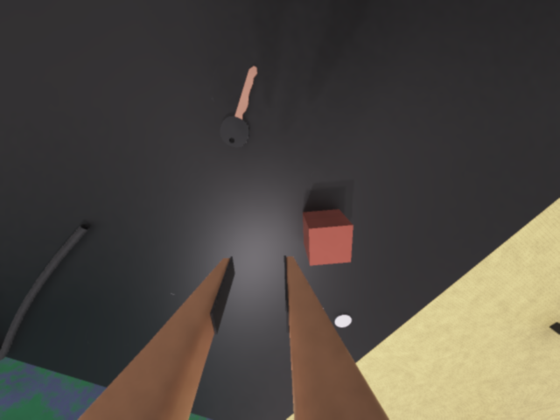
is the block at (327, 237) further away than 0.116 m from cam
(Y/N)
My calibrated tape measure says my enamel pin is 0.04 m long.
Y
